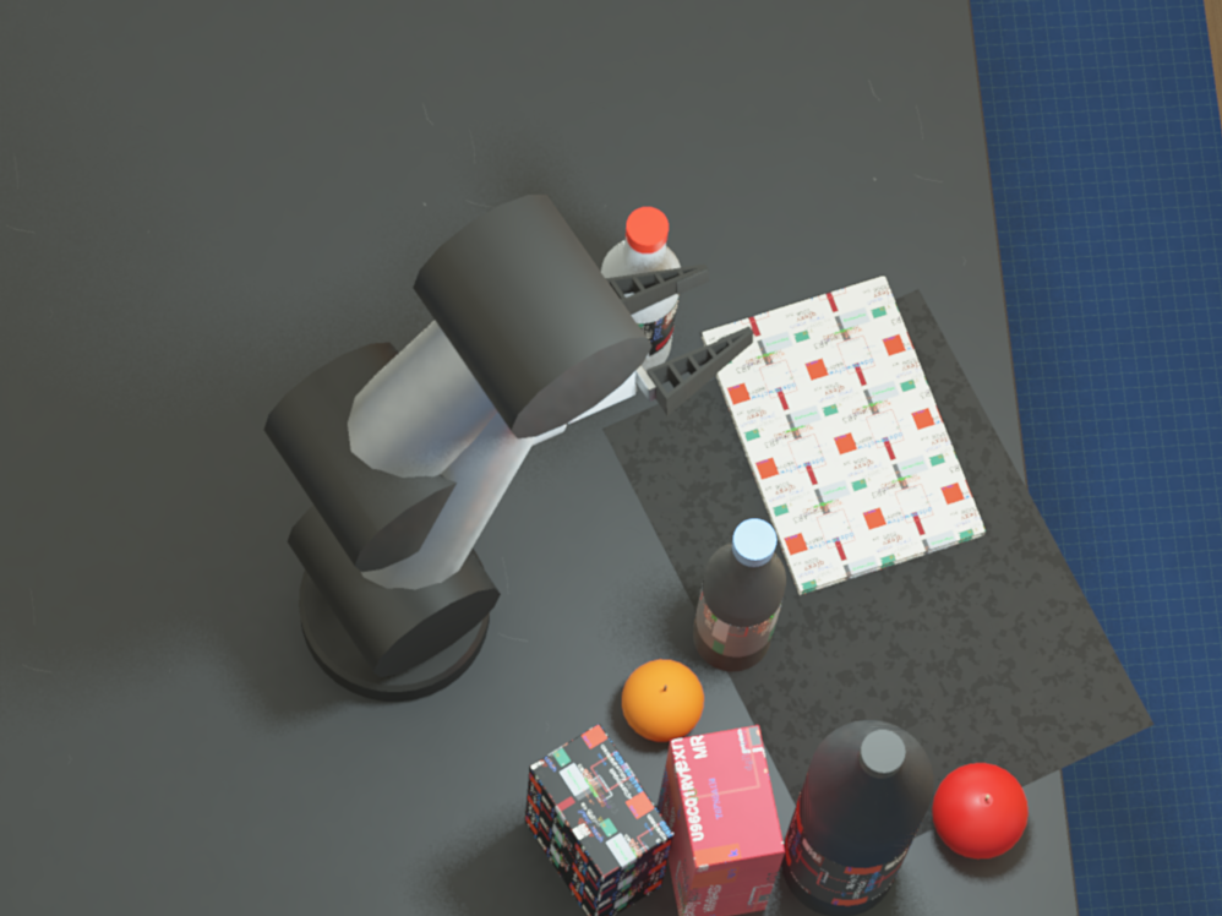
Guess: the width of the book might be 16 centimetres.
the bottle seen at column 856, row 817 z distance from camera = 274 centimetres
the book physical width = 15 centimetres
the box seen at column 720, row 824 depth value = 280 centimetres
